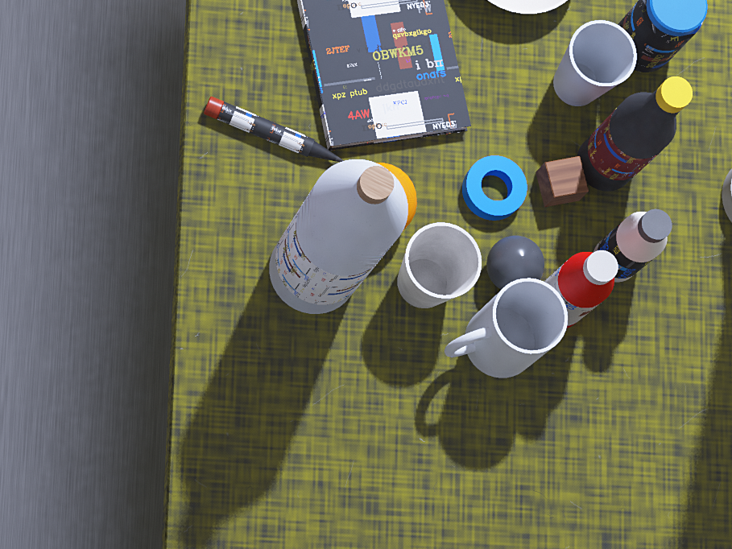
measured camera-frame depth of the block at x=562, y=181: 2.48m.
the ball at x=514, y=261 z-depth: 2.43m.
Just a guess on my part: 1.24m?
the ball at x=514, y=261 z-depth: 2.43m.
